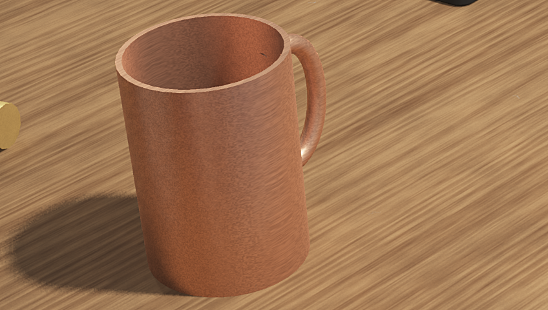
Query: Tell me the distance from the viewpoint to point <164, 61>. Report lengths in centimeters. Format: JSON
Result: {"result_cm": 75.5}
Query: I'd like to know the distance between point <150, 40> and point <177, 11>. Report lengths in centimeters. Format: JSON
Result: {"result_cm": 28.6}
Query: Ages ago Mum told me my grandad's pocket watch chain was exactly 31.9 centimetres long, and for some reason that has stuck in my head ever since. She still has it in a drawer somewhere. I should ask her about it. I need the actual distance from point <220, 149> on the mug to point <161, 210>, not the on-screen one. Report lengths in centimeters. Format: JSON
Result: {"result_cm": 4.9}
